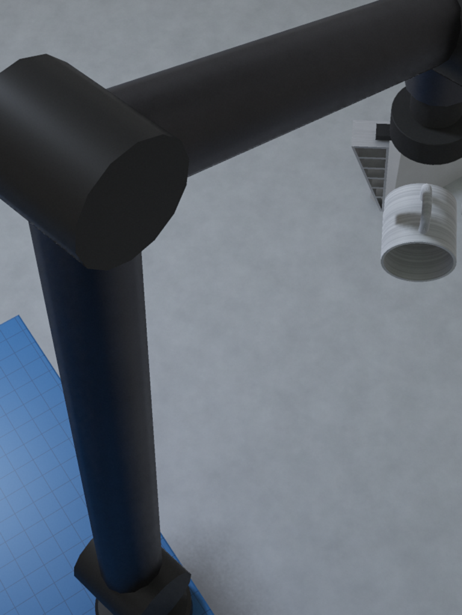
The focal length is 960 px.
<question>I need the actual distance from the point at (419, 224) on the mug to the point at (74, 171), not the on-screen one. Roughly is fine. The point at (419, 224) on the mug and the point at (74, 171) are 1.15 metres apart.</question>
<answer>1.15 metres.</answer>
